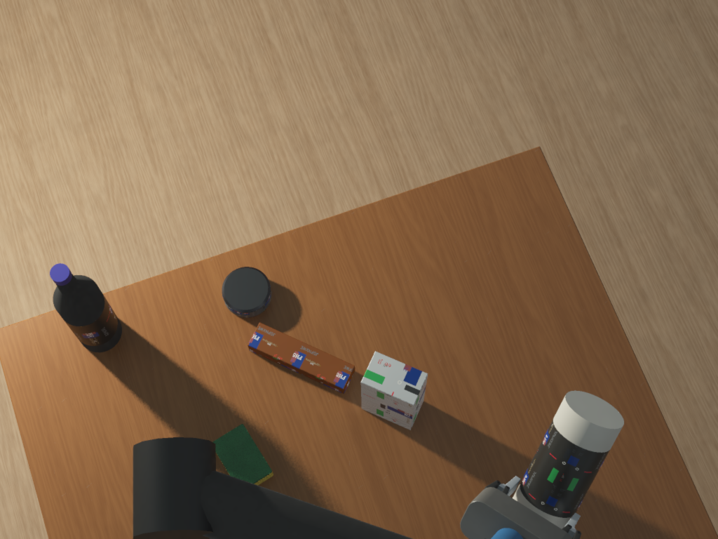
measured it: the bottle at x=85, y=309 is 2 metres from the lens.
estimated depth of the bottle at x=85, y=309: 2 metres.
